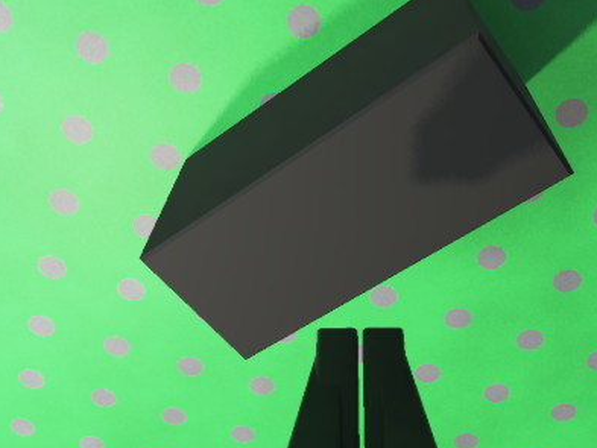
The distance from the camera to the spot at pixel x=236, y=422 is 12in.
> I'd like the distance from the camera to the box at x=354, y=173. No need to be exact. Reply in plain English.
The depth is 7in.
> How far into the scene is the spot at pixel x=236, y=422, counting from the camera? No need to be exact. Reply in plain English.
The depth is 12in.
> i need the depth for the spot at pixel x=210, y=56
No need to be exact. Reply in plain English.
The camera is 9in from the spot at pixel x=210, y=56.
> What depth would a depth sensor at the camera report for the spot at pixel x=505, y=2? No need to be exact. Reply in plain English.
Depth: 8in.
